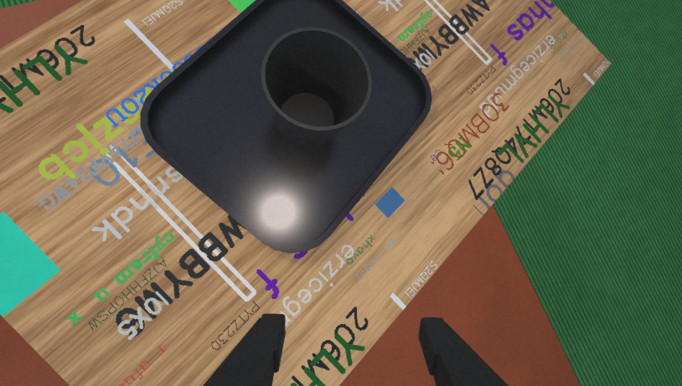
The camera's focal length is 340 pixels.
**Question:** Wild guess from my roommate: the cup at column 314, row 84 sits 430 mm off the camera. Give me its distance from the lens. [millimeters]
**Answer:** It's 343 mm away.

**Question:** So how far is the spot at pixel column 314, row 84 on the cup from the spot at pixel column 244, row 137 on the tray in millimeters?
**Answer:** That's roughly 88 mm.

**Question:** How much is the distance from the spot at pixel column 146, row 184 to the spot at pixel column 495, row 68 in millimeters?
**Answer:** roughly 409 mm

